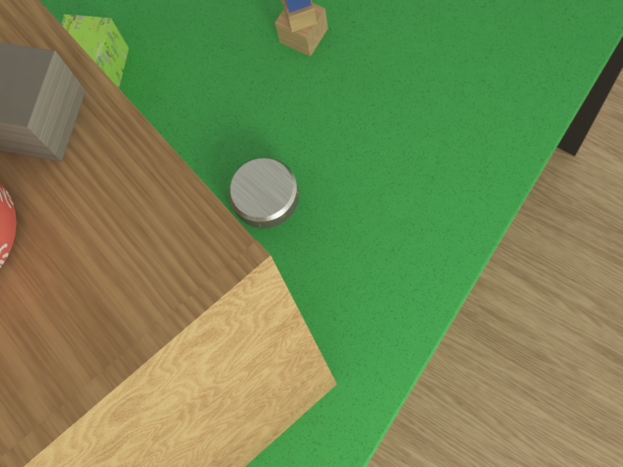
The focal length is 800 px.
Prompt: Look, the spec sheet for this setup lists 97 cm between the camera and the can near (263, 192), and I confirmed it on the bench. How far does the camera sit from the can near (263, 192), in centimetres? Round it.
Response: 97 cm

